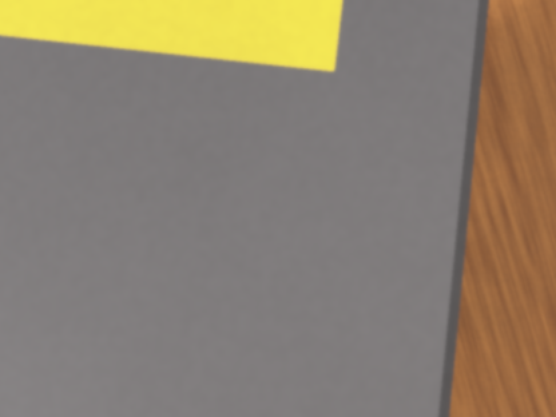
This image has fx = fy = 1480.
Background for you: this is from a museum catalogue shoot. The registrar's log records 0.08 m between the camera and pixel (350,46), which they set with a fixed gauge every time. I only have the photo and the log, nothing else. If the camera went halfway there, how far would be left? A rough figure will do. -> 0.04 m
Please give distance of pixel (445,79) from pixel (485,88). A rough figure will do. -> 0.17 m
